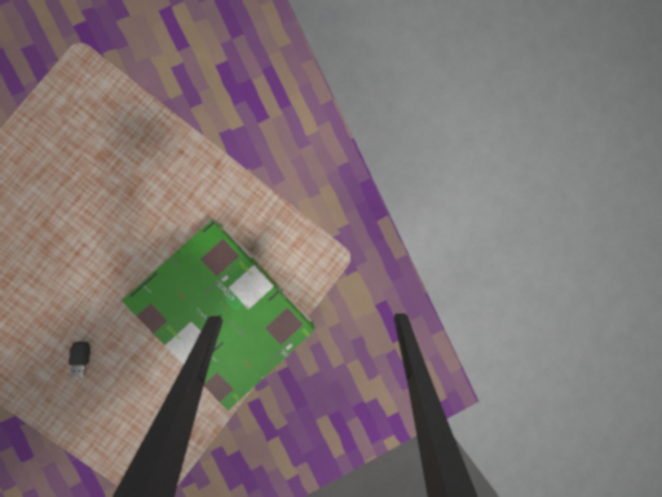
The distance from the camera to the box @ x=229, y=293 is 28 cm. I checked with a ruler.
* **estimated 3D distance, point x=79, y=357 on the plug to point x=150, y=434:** 28 cm
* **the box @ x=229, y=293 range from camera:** 28 cm
